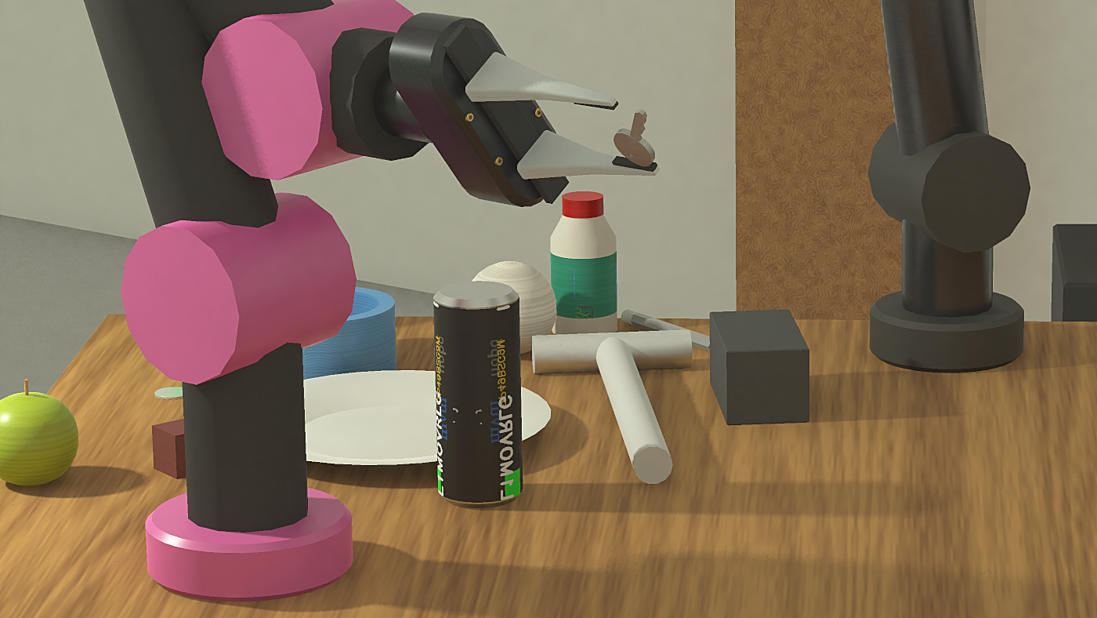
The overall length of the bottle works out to 10 centimeters.
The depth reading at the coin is 254 centimeters.
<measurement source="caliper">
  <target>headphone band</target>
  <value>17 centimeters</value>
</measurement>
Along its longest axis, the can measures 14 centimeters.
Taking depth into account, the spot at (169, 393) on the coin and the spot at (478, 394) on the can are 35 centimeters apart.
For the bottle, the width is 5 centimeters.
